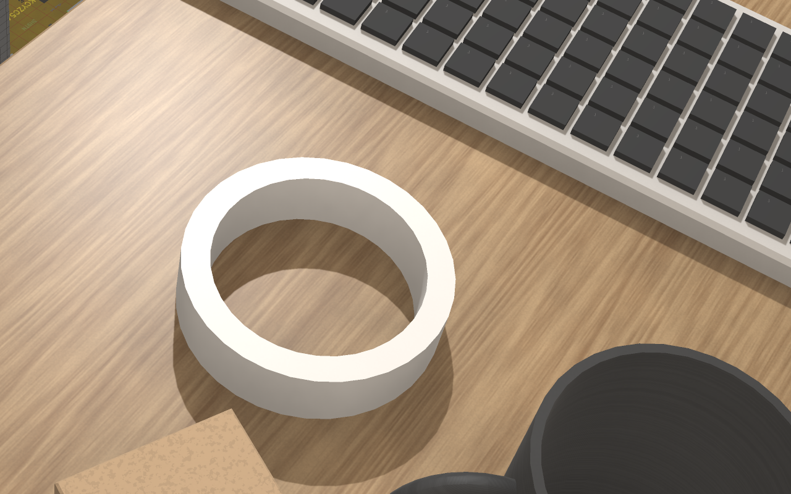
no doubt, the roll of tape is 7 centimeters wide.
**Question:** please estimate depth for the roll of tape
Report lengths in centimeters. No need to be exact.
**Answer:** about 40 centimeters

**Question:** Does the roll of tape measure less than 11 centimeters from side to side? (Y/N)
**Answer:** Y

